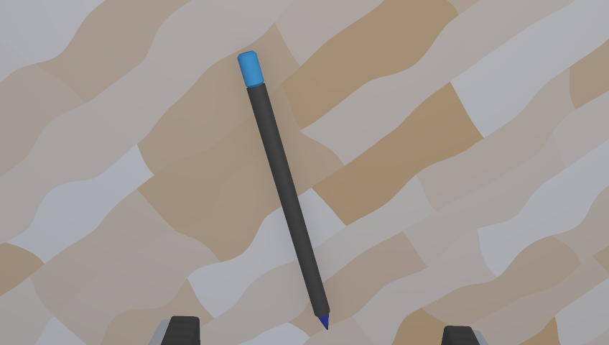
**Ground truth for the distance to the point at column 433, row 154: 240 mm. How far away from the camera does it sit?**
240 mm

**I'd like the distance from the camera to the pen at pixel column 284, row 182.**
231 mm

